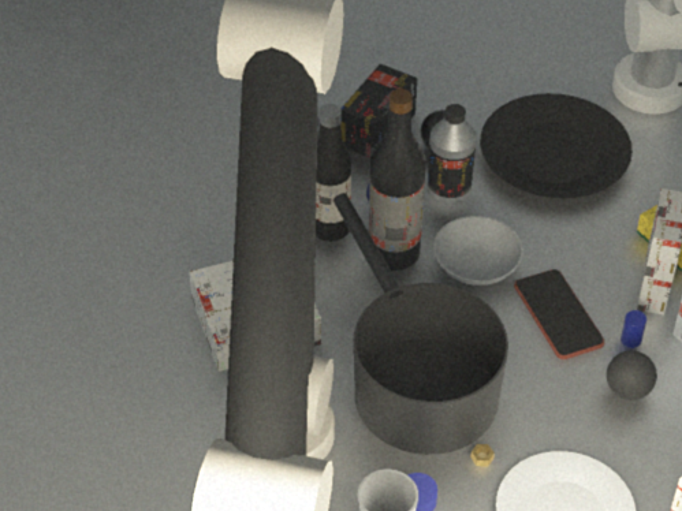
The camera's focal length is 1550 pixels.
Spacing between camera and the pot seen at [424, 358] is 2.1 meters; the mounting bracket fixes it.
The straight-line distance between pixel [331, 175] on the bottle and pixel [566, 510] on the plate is 0.6 meters.
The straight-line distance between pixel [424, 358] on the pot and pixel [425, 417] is 0.2 meters.
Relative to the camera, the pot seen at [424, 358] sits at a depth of 2.1 meters.
